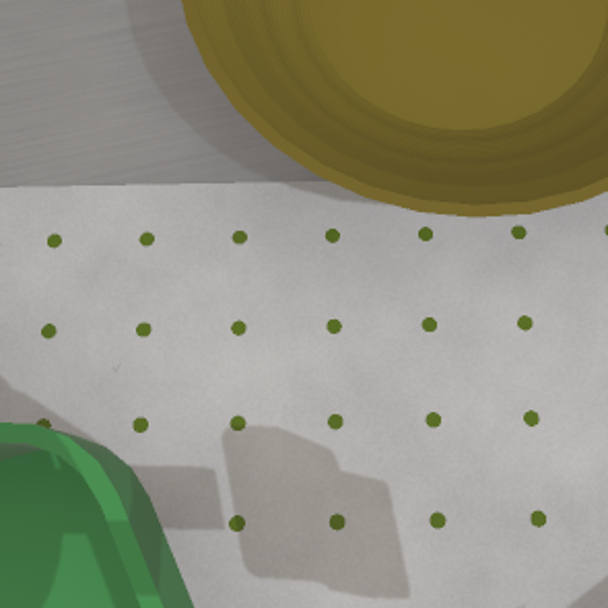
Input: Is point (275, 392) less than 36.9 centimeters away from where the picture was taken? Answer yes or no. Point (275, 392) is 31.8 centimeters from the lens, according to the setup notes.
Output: yes
